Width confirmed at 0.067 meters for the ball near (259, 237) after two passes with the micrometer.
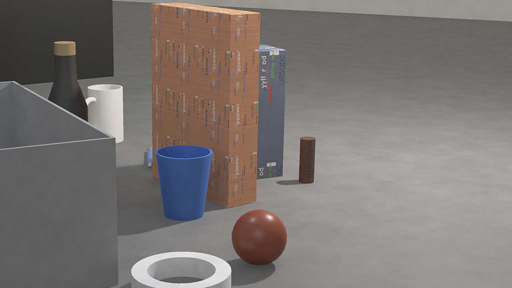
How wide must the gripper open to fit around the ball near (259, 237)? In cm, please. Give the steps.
Actual size = 6.7 cm (from the question)
Answer: 6.7 cm
